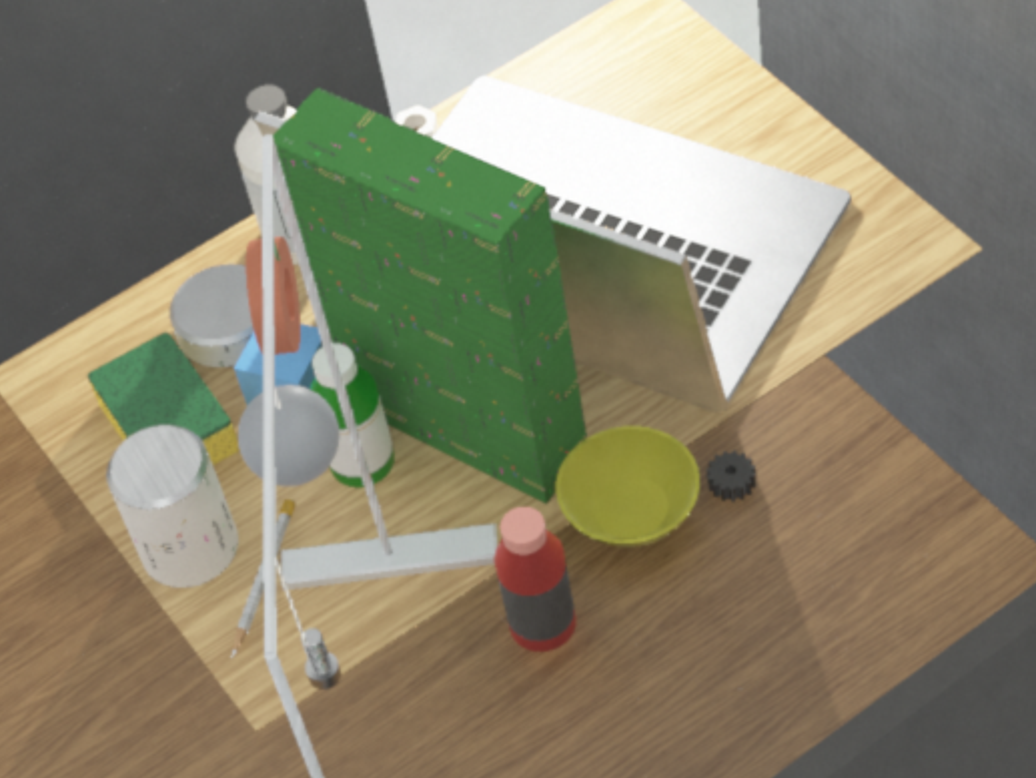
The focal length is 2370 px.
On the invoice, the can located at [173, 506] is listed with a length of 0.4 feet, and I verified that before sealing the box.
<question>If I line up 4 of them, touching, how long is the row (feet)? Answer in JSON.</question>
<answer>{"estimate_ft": 1.6}</answer>
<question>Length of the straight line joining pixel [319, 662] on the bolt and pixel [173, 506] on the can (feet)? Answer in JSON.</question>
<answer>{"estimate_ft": 1.3}</answer>
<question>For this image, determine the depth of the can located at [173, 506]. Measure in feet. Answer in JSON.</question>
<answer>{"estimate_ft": 5.4}</answer>
